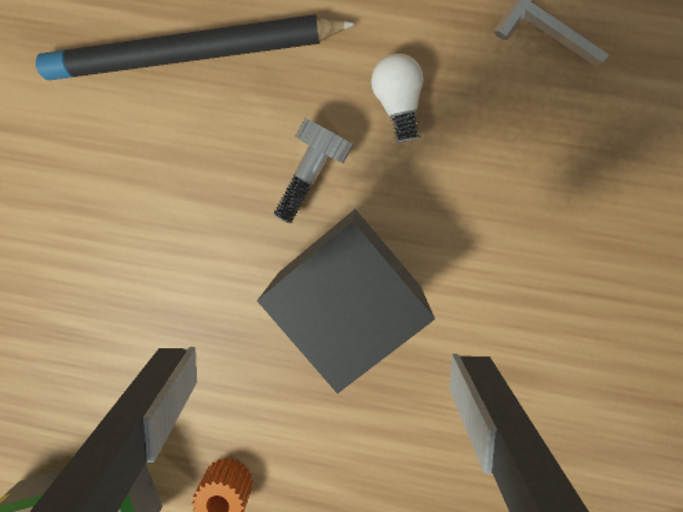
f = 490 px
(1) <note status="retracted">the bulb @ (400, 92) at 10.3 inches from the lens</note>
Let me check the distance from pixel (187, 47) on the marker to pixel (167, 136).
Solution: 1.7 inches
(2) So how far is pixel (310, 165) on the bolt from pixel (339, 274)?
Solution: 2 inches
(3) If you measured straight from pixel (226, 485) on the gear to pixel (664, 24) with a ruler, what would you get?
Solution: 10.9 inches
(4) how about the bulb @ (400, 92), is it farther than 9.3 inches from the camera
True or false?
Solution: false
